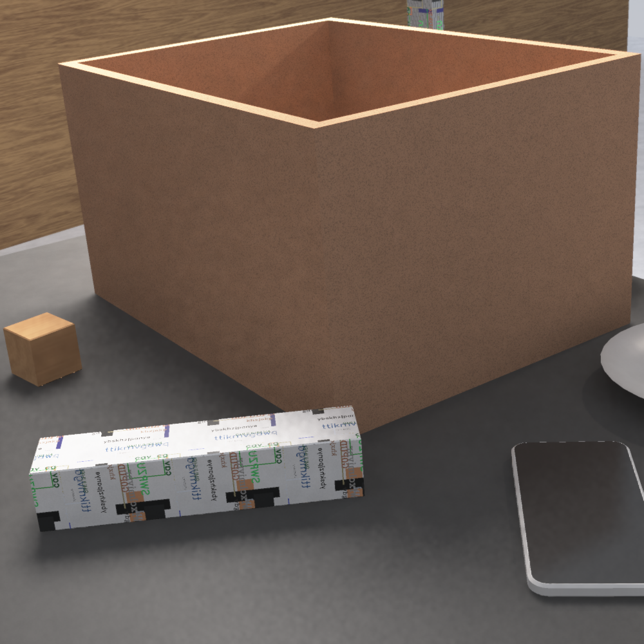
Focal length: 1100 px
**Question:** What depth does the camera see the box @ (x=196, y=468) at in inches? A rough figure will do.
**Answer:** 27 inches.

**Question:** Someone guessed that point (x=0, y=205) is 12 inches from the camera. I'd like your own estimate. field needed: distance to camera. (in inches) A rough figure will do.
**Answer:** 134 inches.

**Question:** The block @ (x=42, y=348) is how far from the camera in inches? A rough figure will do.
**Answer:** 34 inches.

